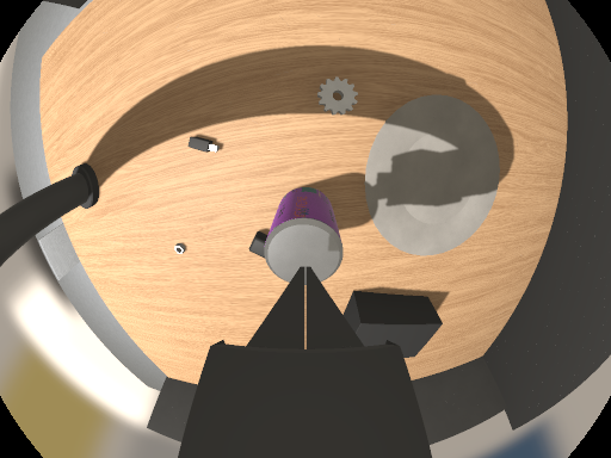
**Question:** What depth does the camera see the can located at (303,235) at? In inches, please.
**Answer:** 7.3 inches

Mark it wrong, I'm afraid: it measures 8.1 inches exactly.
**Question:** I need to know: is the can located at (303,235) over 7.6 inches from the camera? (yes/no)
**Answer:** Yes

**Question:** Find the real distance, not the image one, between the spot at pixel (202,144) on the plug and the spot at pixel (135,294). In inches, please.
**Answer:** 17.7 inches

